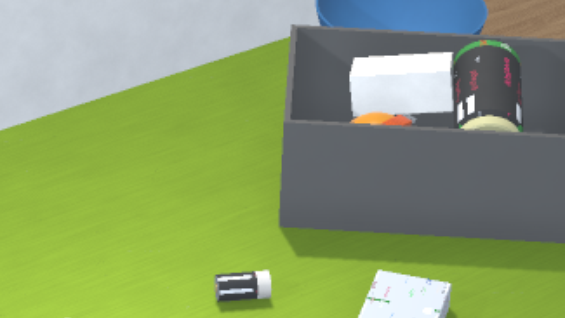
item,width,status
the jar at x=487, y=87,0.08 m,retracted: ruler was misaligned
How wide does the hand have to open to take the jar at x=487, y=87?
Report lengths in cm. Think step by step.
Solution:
Distance ≈ 230.4 cm
Edge pixels: (454, 86), (520, 86)
Apparent span = 520 − 454 = 66 px
Focal length ≈ 2320 px
Physical span = distance × apparent span / focal length = 230.4 × 66 / 2320 = 6.6 cm
